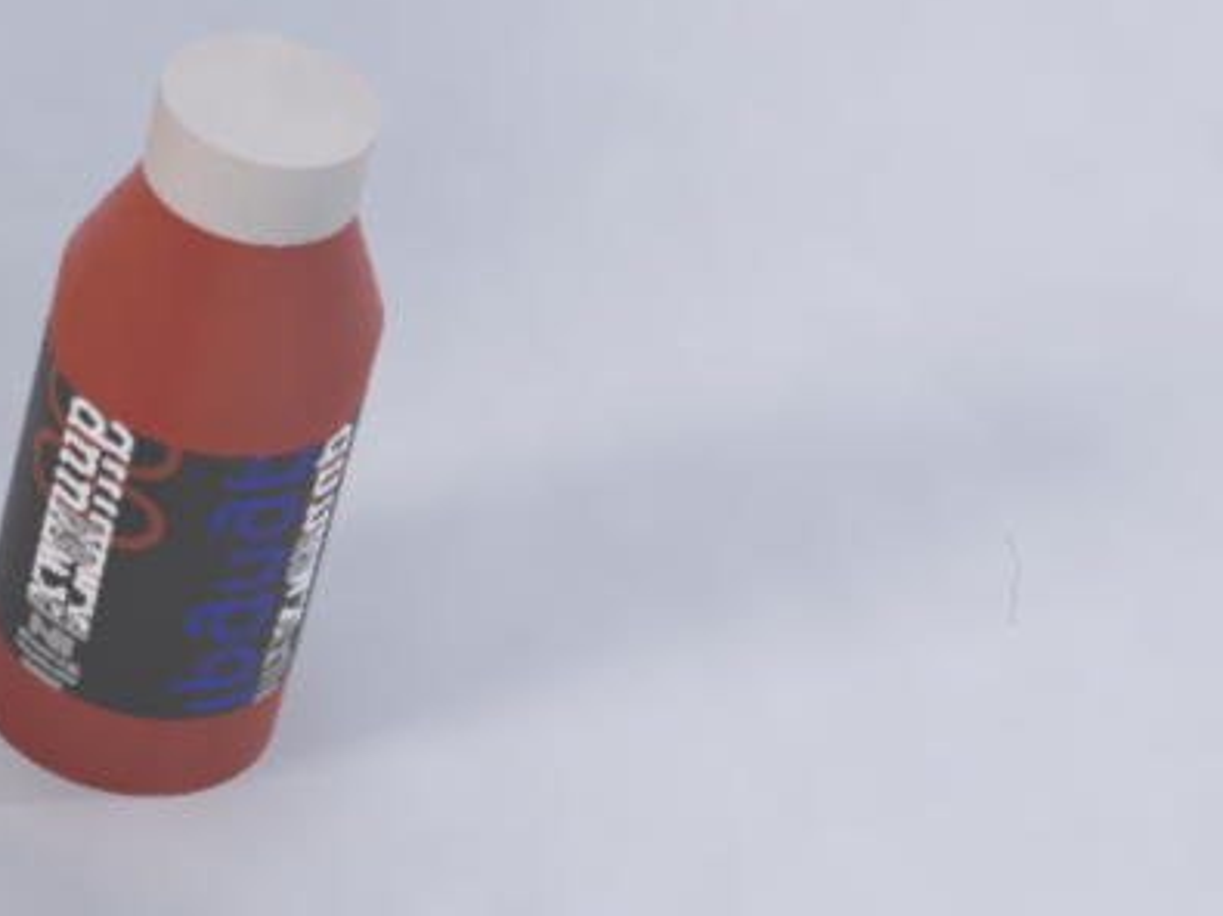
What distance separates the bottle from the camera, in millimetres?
Approximately 717 millimetres.
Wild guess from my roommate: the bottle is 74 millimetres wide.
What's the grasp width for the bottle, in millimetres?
Approximately 45 millimetres.
